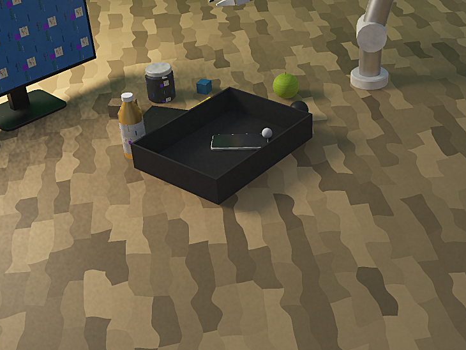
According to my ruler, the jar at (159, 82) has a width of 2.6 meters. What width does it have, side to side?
I think there's been a mix-up: it looks like 0.08 meters, not 2.6 meters.
